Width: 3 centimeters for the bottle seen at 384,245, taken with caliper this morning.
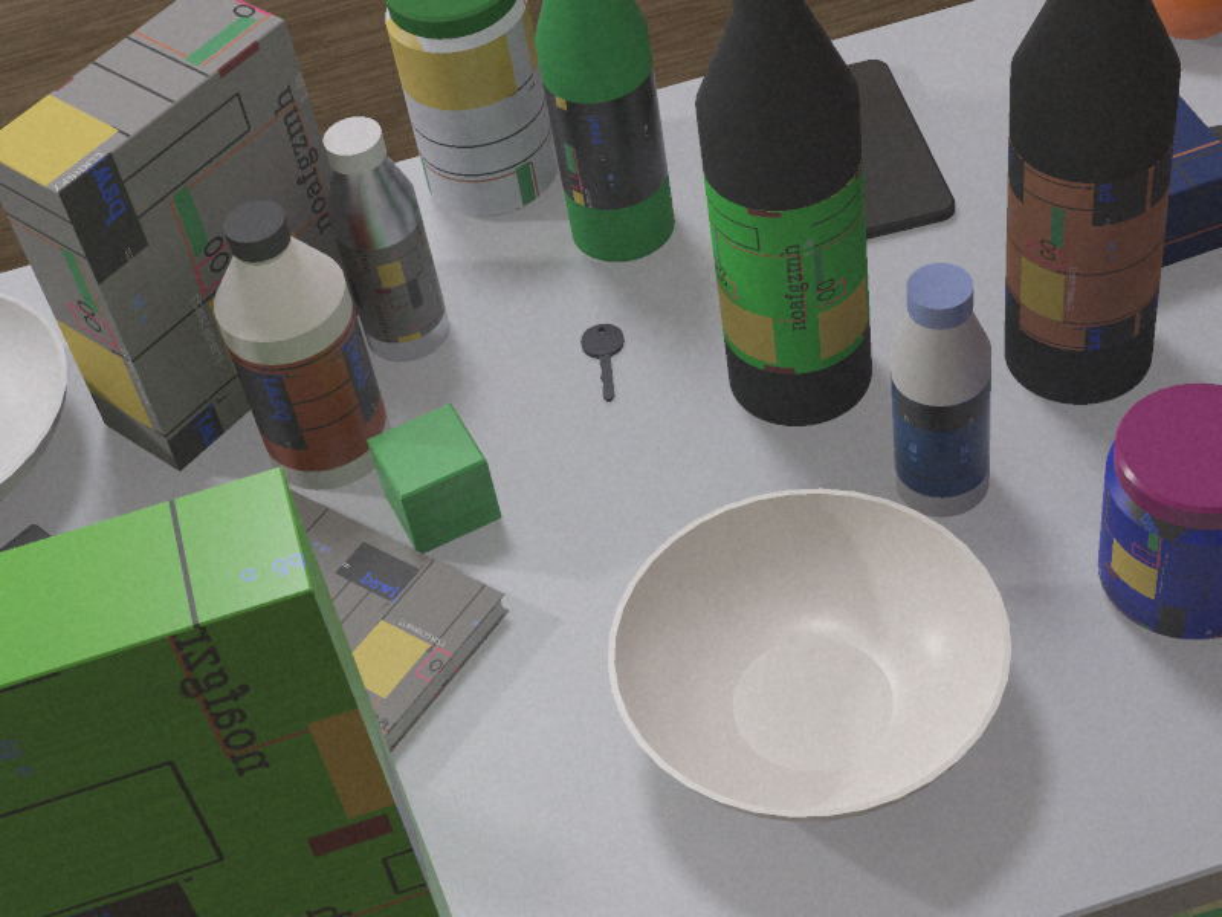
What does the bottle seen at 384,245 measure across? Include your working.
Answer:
Physical size ≈ 3.0 cm (given)
Answer: 3.0 cm
